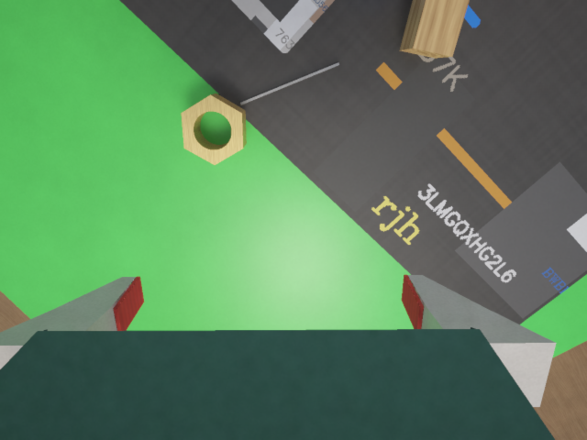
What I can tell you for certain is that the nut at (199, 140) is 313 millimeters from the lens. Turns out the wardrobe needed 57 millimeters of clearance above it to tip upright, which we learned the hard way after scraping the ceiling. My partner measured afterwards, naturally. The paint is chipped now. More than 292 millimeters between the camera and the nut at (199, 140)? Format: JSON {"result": true}
